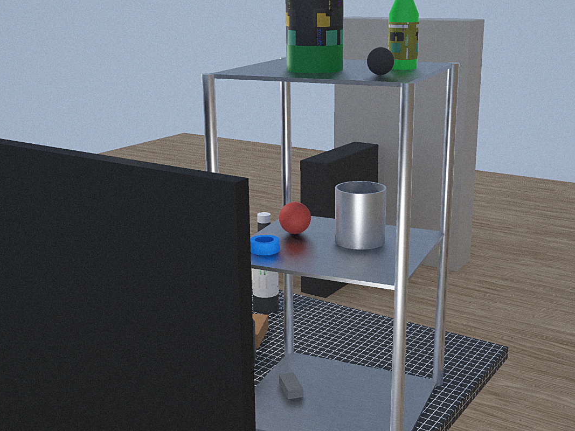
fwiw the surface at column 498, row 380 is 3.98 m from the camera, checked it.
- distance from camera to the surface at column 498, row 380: 3.98 m
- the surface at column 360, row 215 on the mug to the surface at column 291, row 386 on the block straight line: 0.51 m
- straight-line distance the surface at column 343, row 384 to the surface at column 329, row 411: 0.14 m
